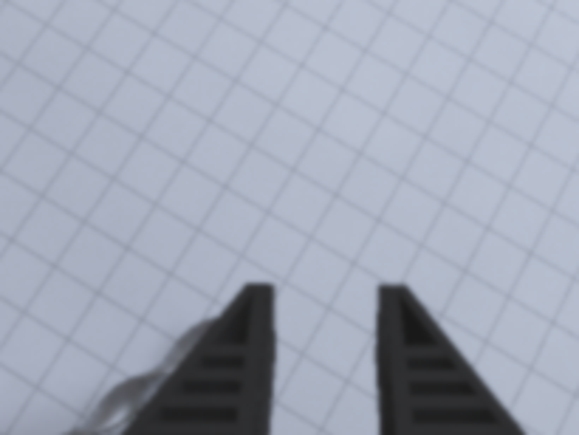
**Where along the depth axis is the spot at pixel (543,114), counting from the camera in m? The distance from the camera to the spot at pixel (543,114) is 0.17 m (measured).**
0.17 m.

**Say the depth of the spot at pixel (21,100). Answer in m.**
That's 0.169 m.

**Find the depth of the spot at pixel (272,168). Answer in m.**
The camera is 0.168 m from the spot at pixel (272,168).

